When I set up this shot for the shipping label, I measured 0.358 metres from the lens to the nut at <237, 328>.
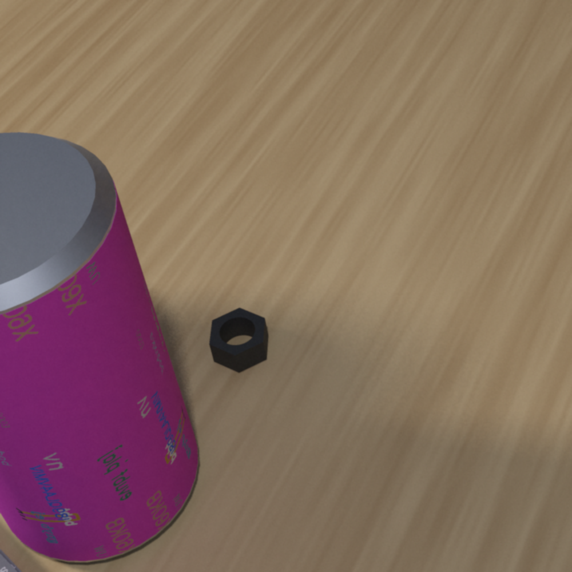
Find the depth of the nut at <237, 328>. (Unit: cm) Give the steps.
Distance from the camera: about 35.8 cm (from the question)
So the depth is 35.8 cm.
